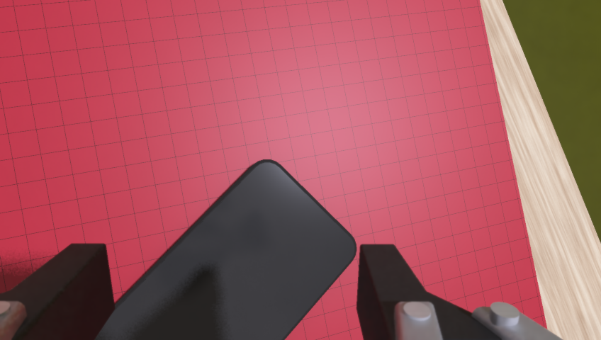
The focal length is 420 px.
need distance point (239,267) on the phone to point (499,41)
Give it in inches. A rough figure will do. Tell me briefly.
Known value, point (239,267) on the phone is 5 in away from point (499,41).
It comes to 5 in.
